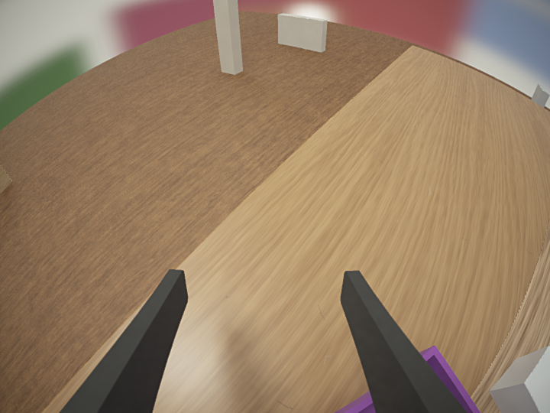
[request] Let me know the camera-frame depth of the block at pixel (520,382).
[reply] 7.8 cm
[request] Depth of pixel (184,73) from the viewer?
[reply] 244.2 cm
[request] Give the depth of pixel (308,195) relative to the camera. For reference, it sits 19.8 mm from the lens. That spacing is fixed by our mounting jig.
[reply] Roughly 19.8 cm. The 19.8 mm figure must have the wrong number or unit.
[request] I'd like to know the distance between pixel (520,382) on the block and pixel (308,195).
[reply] 18.5 cm
